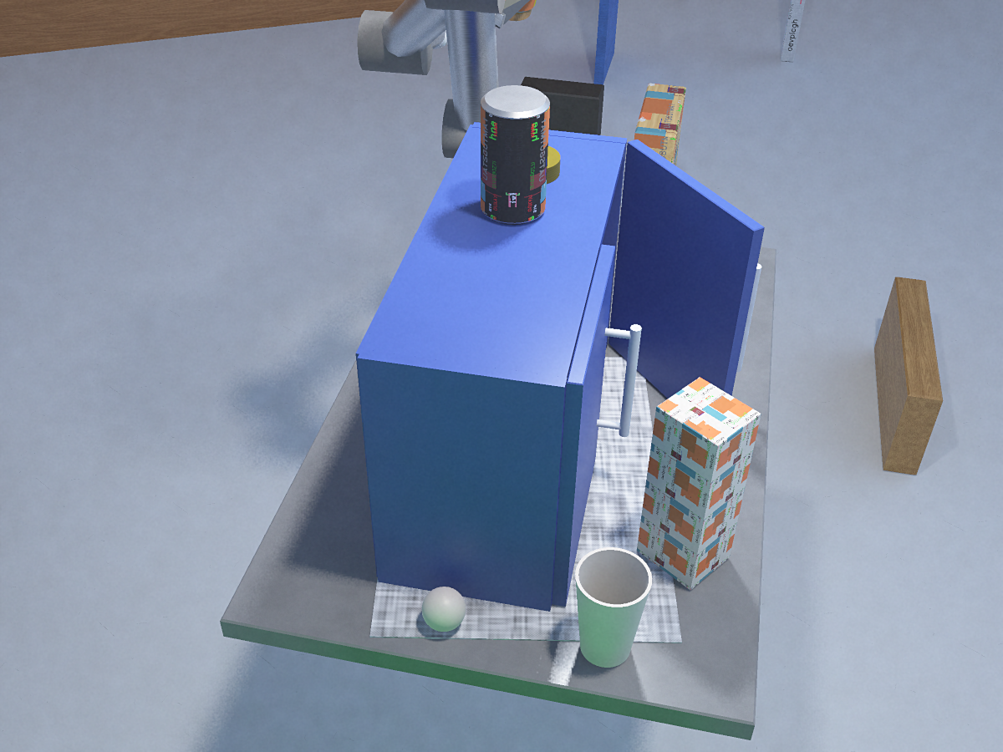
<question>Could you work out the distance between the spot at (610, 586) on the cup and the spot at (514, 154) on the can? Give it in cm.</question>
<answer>42.1</answer>
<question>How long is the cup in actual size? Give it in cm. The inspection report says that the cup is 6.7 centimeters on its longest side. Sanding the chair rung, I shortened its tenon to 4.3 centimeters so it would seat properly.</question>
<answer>6.7</answer>
